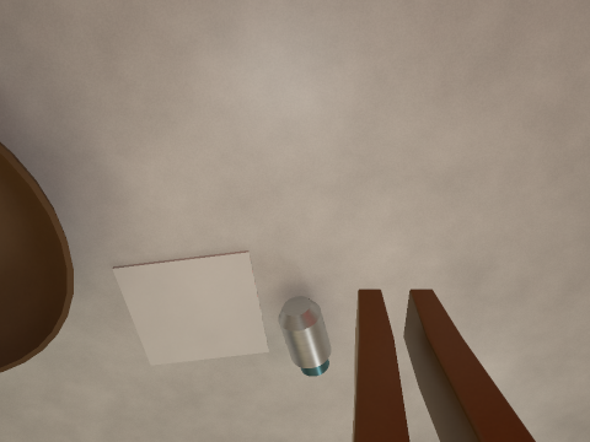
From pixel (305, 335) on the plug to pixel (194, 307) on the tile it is 0.07 m.
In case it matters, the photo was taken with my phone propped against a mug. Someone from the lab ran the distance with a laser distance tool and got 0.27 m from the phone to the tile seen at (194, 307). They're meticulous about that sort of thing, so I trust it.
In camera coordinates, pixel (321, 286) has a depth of 0.27 m.
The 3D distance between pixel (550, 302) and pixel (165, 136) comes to 0.26 m.
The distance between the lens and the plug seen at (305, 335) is 0.25 m.
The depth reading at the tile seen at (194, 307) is 0.27 m.
